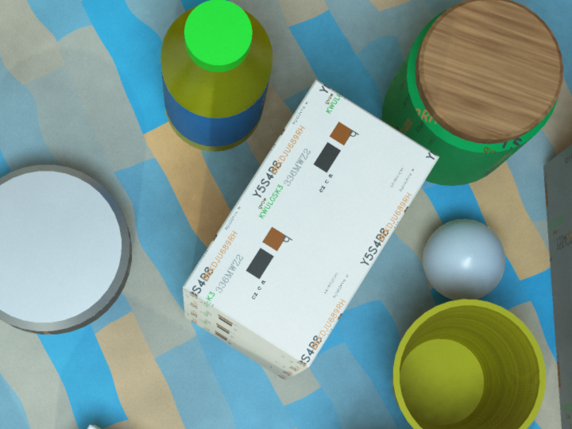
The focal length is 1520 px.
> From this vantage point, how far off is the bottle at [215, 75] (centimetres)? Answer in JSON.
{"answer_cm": 69}
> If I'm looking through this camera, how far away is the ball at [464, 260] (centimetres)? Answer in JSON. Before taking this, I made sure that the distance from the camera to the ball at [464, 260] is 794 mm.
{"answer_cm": 79.4}
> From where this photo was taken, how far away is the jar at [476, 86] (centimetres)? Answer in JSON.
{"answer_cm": 72.1}
